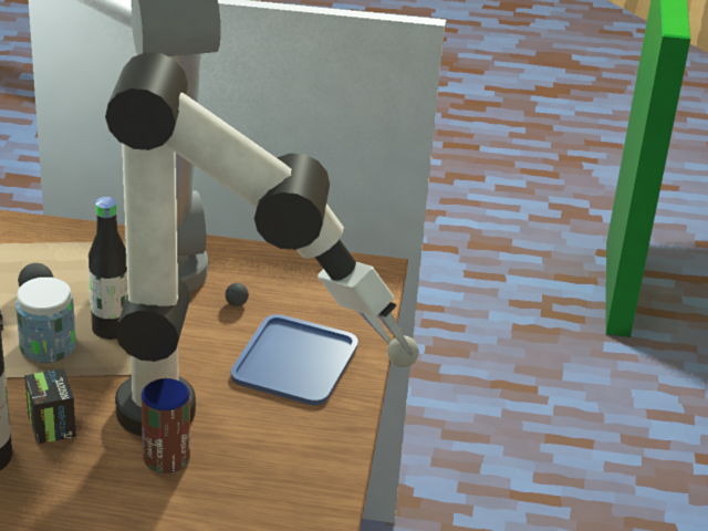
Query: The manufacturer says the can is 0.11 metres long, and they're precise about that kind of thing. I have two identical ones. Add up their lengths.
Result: Going by the figure you gave, it's 0.22 metres.
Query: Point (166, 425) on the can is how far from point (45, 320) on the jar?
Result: Straight line: 0.25 metres.
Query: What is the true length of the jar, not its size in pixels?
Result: 0.1 metres.
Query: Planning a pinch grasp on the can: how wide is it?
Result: 0.05 metres
